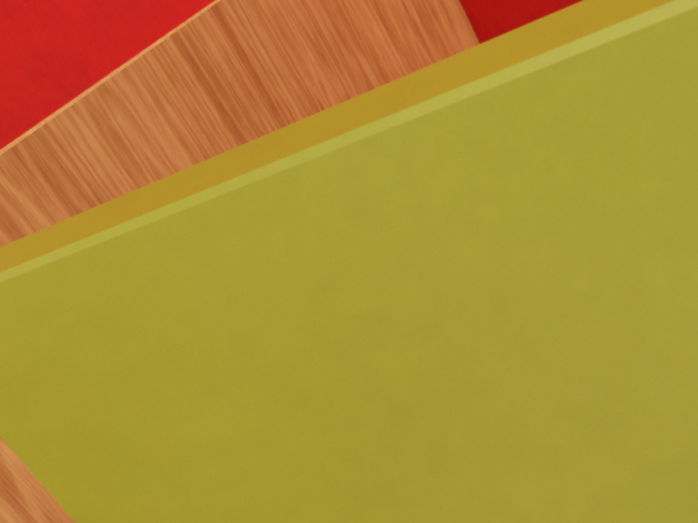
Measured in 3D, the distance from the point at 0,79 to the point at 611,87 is 1300 mm.
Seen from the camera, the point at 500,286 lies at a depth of 193 mm.
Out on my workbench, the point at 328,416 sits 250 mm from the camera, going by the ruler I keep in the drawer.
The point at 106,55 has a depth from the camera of 1329 mm.
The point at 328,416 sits 250 mm from the camera.
